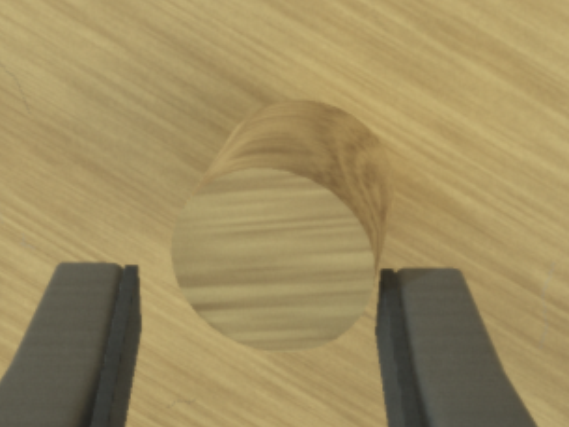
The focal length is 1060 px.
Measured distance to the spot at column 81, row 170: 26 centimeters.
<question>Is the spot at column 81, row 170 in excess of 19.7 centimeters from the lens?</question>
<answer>yes</answer>
